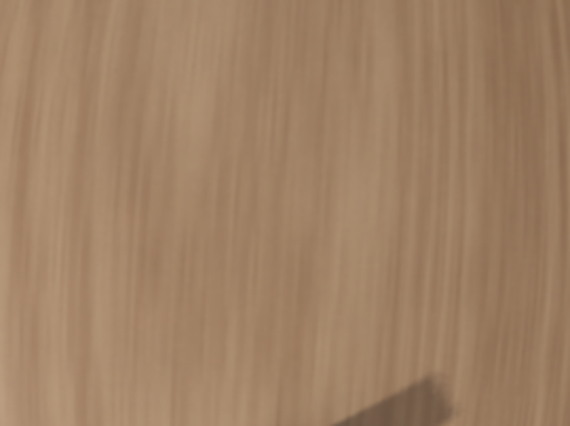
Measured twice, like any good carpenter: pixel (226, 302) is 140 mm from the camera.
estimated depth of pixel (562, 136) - 151 mm
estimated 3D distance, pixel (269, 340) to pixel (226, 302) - 15 mm
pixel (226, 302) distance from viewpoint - 140 mm
